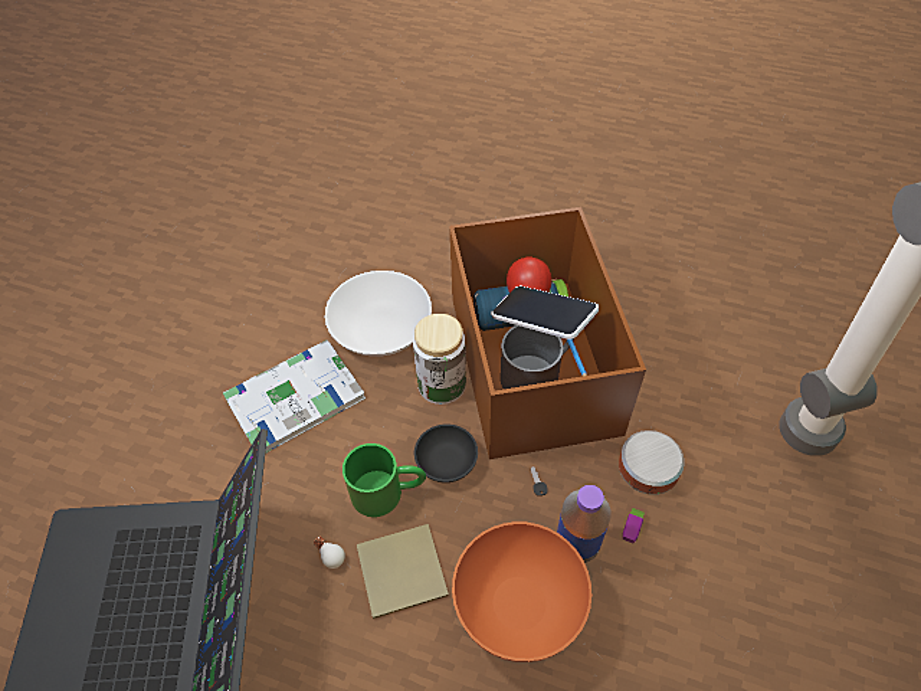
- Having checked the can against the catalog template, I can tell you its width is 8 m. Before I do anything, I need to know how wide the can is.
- That 8 m doesn't fit this picture. I'd estimate 8cm.
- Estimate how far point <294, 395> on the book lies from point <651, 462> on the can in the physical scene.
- Roughly 52cm.
